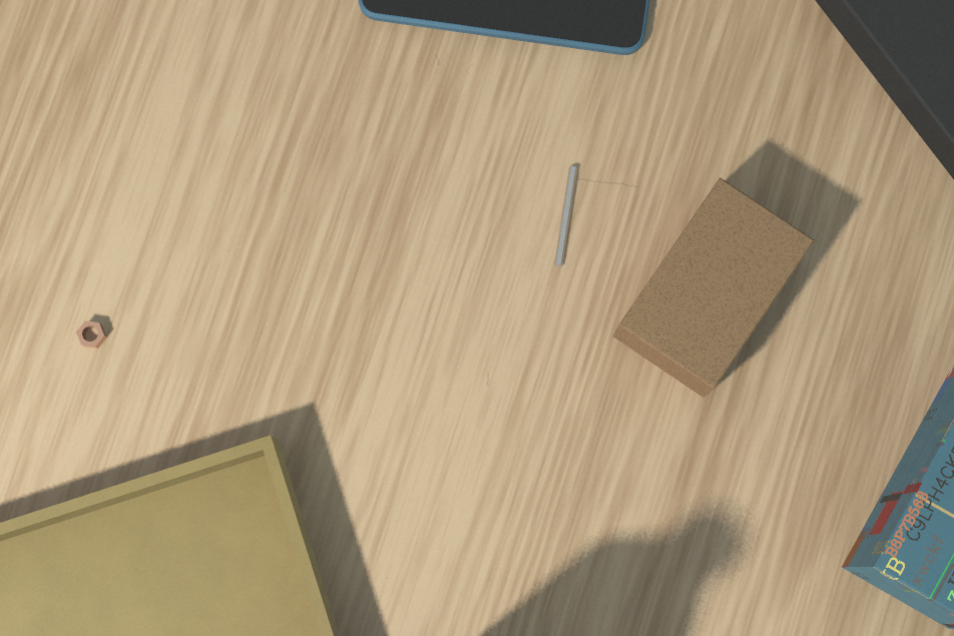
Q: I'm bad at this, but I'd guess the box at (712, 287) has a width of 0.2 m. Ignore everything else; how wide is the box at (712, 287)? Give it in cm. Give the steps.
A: Depth ≈ 82.4 cm
Opposite edges: (666, 256), (760, 319)
Size in the image = √((760 − 666)² + (319 − 256)²) = 113 px
Focal length ≈ 1660 px
Physical size = depth × size in the image / focal length = 82.4 × 113 / 1660 = 5.6 cm
